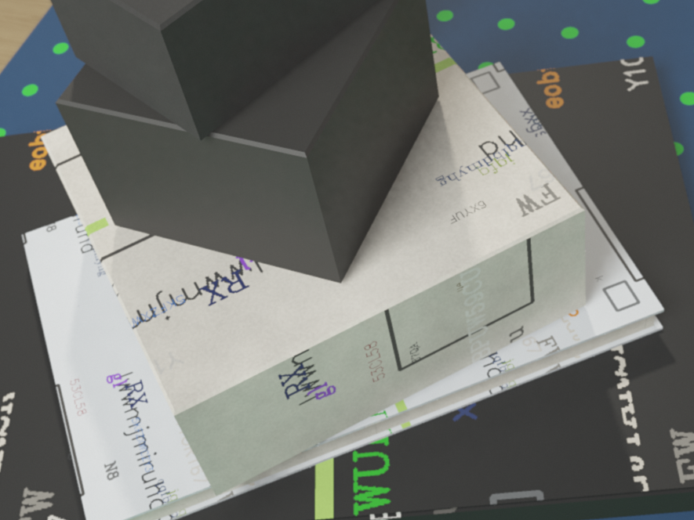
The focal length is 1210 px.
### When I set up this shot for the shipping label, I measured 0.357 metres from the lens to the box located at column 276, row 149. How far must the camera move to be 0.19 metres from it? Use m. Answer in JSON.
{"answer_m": 0.167}

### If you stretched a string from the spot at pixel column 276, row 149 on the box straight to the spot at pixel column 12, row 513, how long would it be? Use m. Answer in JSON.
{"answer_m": 0.188}

